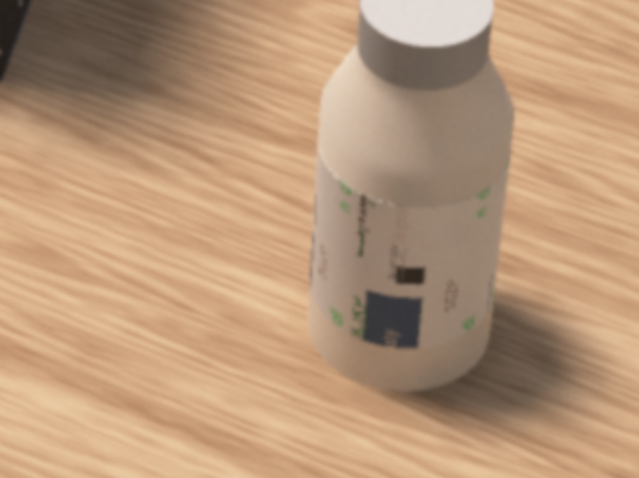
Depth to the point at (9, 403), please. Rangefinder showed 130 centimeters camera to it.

130 centimeters.

